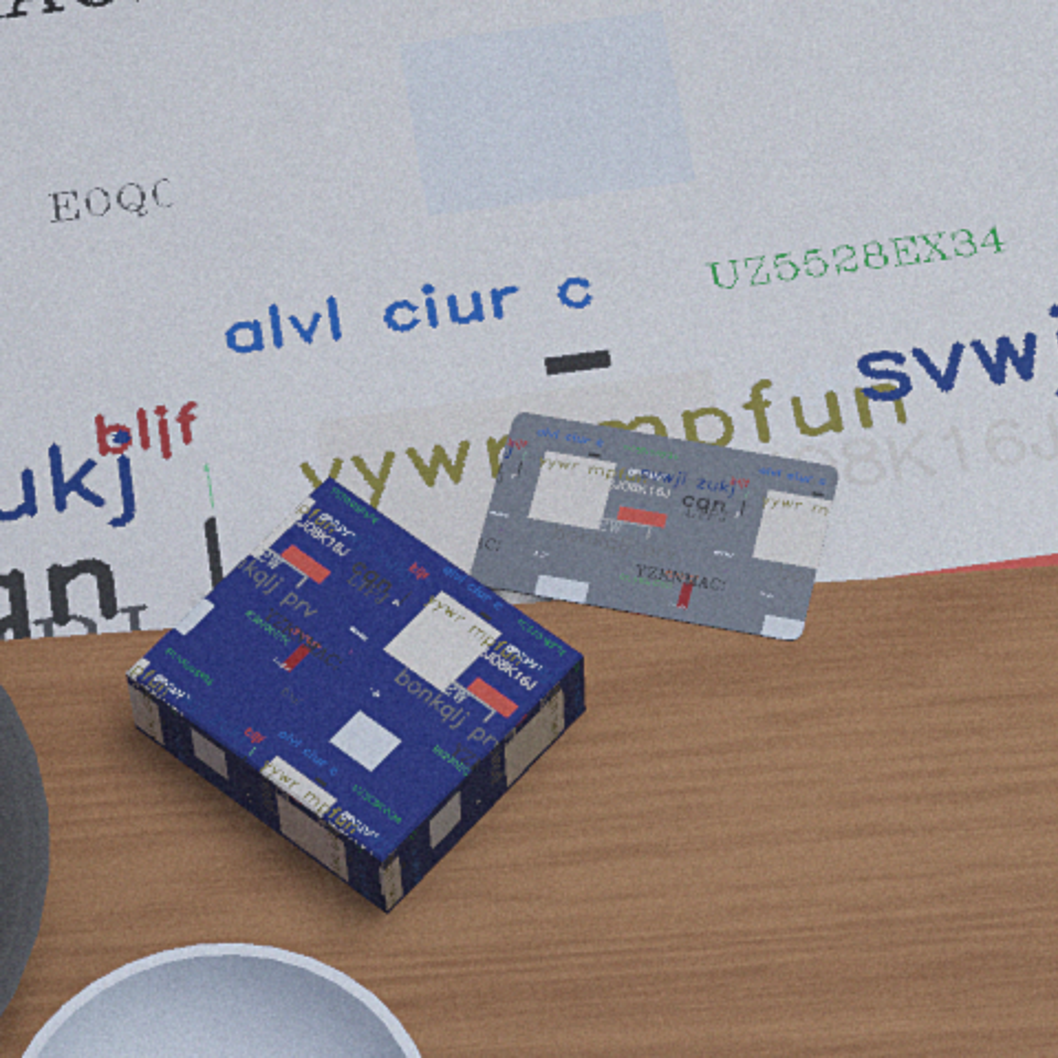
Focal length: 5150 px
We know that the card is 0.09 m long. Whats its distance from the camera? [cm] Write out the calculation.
Physical size = 9.0 cm (from the question)
Endpoints: (492, 496), (818, 555)
Apparent size = √((818 - 492)² + (555 - 496)²) = 331 px
Distance = focal length · physical size / apparent size = 5150 · 9.0 / 331 = 140.0 cm
